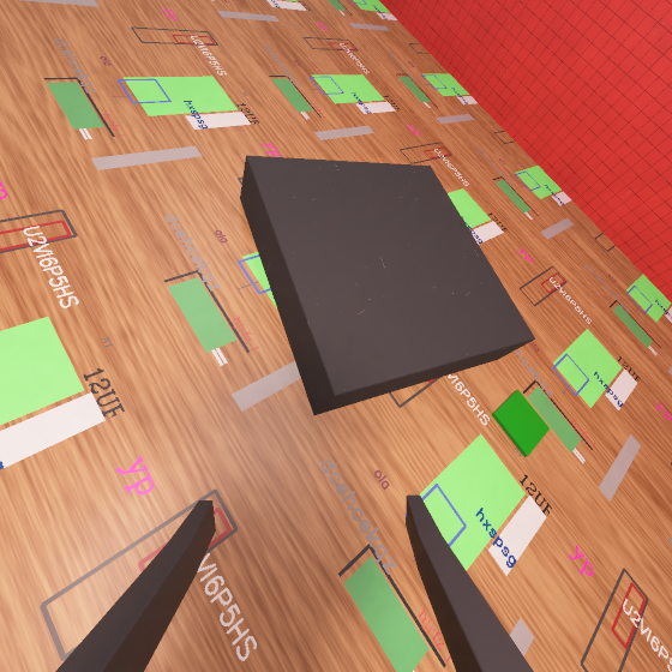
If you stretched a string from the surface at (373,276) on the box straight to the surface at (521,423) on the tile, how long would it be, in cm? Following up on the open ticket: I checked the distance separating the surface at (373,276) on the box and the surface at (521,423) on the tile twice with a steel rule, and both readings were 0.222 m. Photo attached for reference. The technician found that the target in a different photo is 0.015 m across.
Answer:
22.2 cm
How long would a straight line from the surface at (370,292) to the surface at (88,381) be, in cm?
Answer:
about 23 cm
